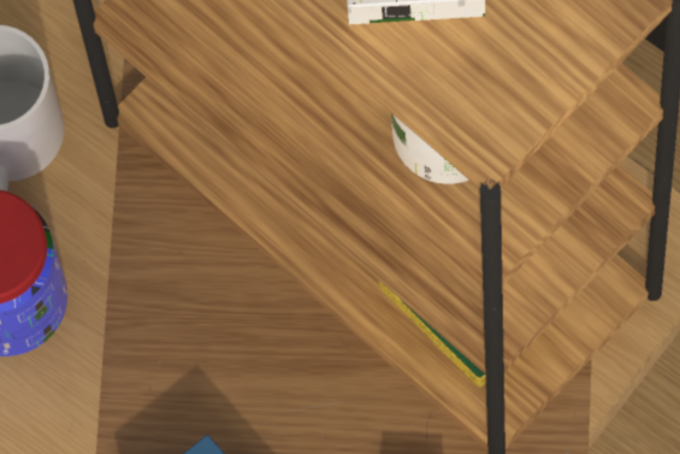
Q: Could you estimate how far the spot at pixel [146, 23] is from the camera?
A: 2.85 m.
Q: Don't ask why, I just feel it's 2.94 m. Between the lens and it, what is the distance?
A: 2.85 m.
